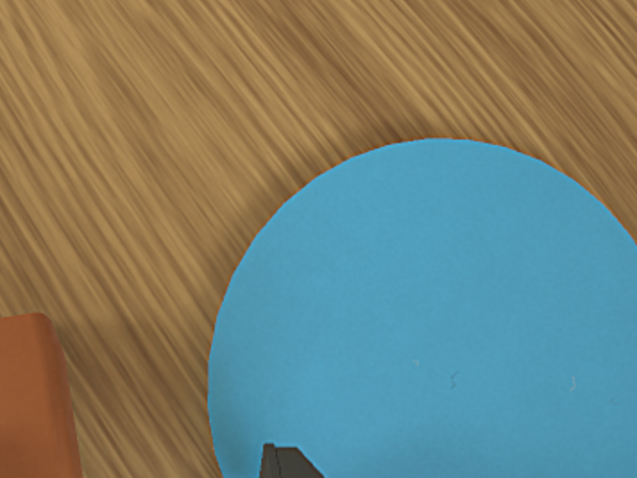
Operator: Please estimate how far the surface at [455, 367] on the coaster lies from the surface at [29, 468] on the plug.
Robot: 7.2 cm.
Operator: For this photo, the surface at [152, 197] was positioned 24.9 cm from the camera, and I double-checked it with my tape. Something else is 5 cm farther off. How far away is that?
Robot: 29.9 cm.
